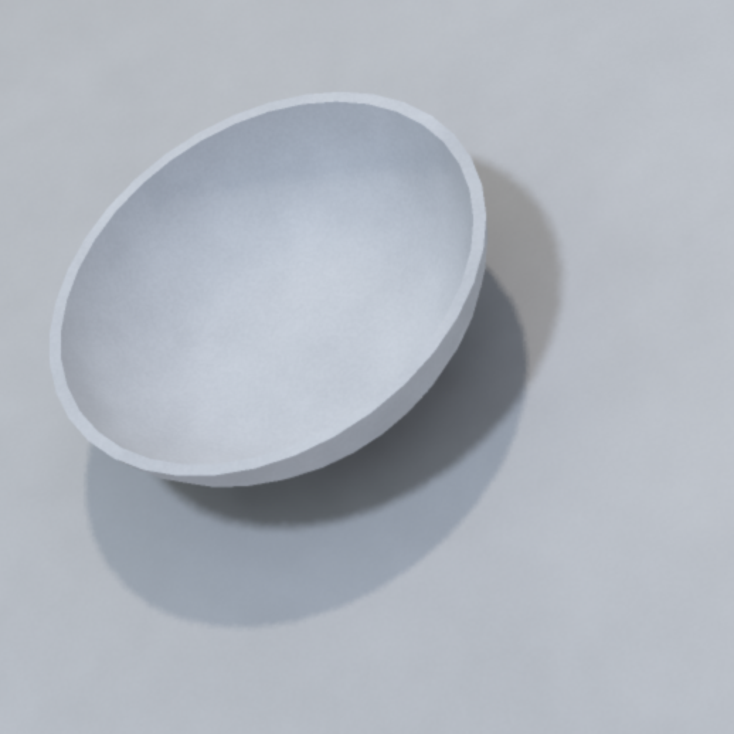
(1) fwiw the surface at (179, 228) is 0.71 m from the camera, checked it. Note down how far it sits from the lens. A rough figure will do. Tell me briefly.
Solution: Along the camera's viewing axis, the surface at (179, 228) is 0.71 m out.
